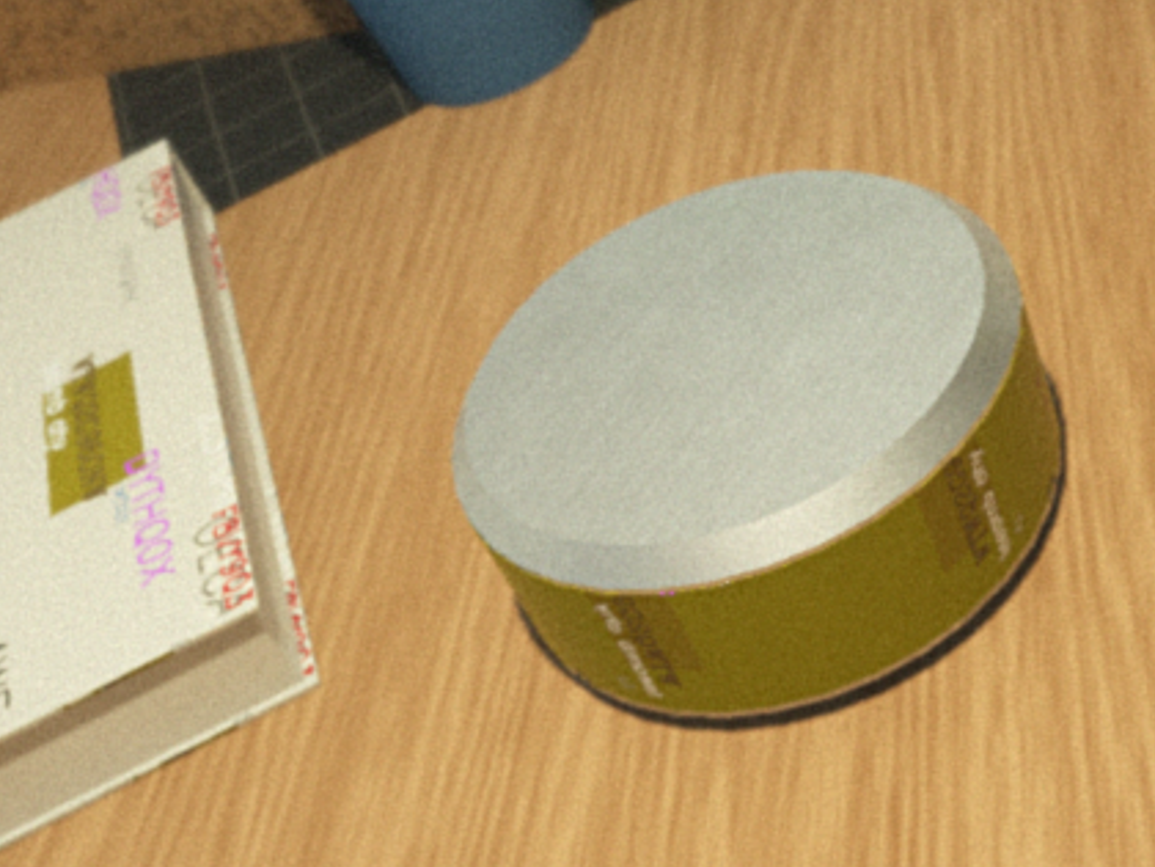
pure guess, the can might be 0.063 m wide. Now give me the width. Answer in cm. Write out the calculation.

Distance ~ 23.6 cm
Edge pixels: (505, 574), (1027, 313)
Span in pixels = sqrt((1027 - 505)**2 + (574 - 313)**2) = 584 px
Focal length ~ 1760 px
Actual span = distance * span in pixels / focal length = 23.6 * 584 / 1760 = 7.8 cm
